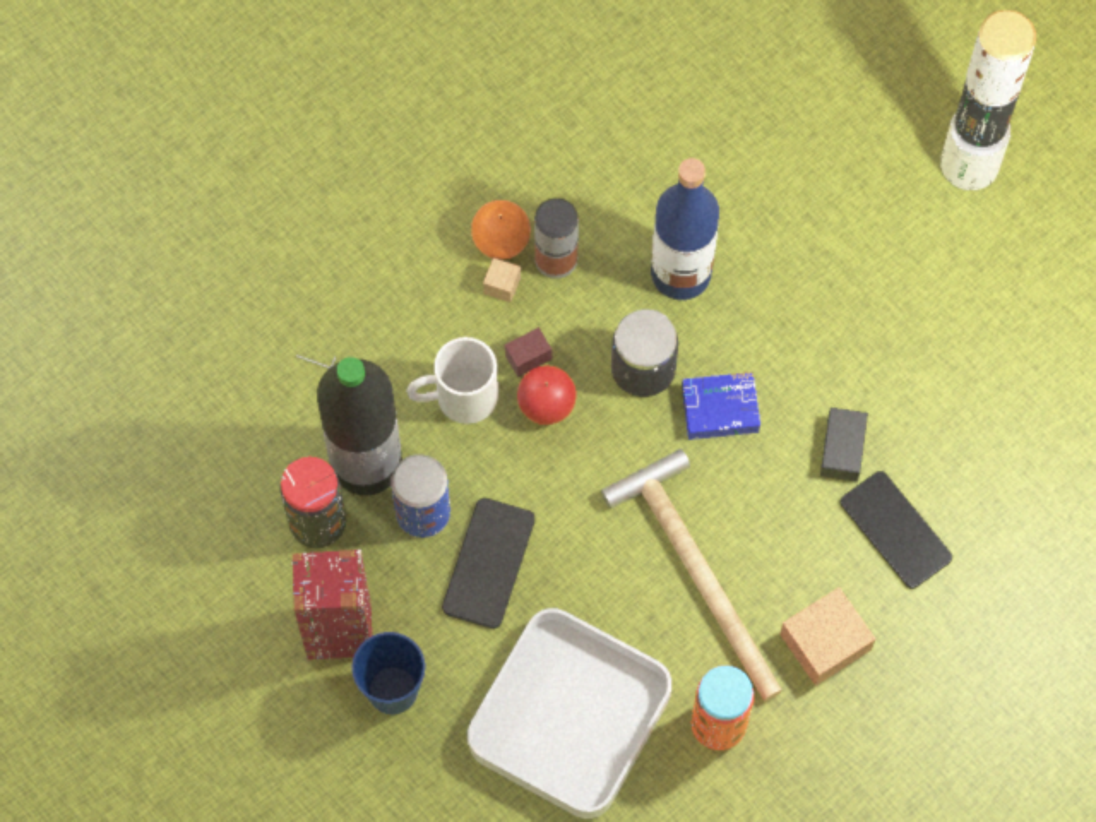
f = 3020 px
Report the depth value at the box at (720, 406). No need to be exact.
3.7 metres.

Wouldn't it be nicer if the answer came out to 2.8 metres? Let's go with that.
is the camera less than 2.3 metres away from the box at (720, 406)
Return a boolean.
False

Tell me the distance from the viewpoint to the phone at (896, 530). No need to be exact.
3.6 metres.

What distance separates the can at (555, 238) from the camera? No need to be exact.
3.6 metres.

